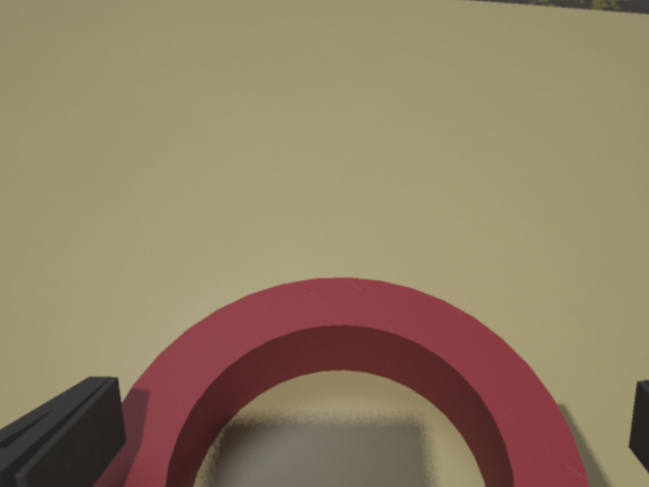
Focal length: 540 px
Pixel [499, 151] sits 23.4cm from the camera.
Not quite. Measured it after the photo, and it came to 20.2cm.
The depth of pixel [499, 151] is 20.2cm.
